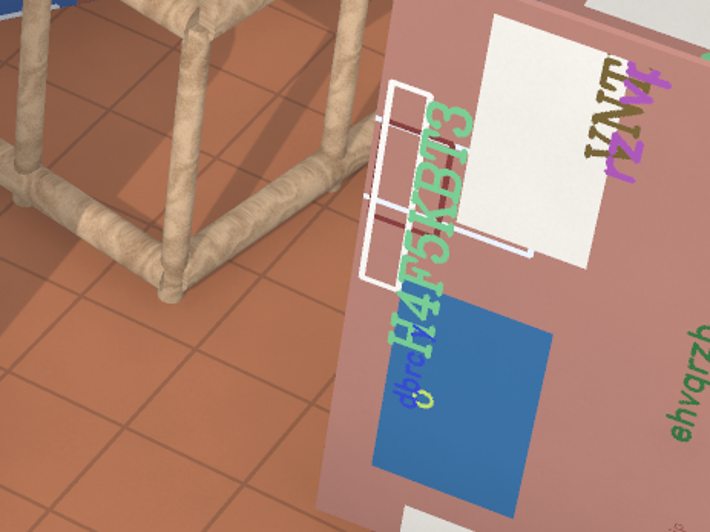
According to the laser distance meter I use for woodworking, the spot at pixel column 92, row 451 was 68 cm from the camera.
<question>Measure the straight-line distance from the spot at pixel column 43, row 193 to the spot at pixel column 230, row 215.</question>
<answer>4.3 cm</answer>
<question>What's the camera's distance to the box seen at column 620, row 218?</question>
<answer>59.3 cm</answer>
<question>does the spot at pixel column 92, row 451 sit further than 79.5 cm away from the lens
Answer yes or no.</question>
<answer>no</answer>
